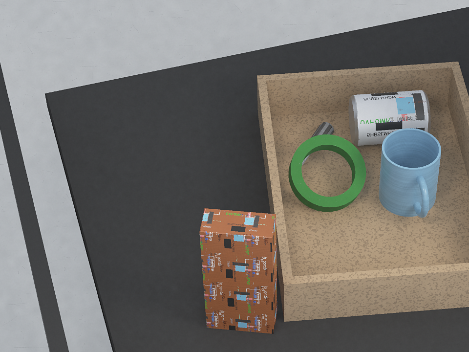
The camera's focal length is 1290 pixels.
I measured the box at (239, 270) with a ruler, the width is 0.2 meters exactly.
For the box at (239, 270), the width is 0.2 meters.
